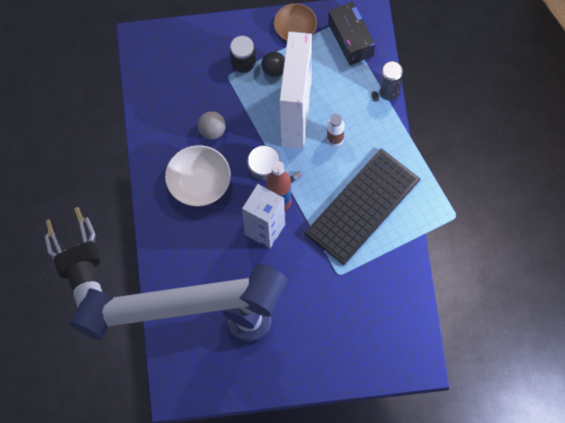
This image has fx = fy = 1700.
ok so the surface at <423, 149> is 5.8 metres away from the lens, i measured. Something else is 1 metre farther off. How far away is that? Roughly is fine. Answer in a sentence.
Going by the figure you gave, it's 6.8 metres.
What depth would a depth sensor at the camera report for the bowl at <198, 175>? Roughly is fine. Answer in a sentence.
The camera is 4.8 metres from the bowl at <198, 175>.
